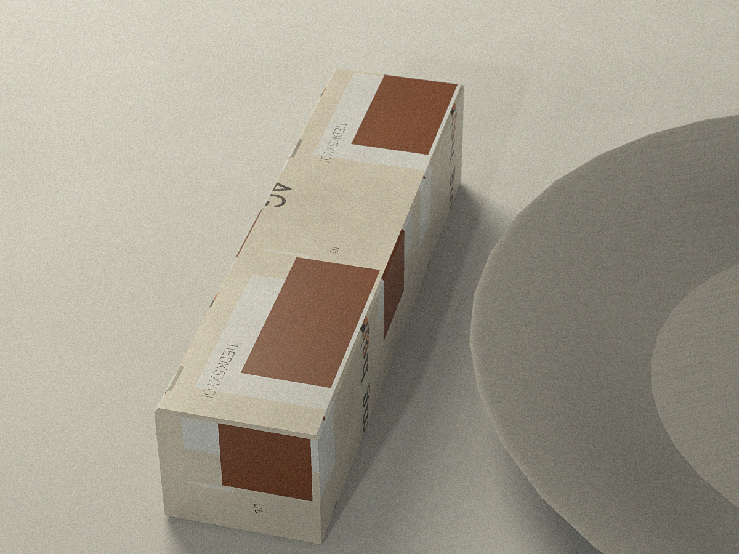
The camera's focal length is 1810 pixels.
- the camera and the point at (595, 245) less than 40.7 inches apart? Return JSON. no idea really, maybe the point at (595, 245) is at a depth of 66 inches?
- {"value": true}
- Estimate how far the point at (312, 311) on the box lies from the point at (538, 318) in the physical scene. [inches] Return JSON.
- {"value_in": 2.7}
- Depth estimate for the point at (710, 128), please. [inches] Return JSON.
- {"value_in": 22.5}
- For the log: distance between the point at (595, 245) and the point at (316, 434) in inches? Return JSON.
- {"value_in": 5.3}
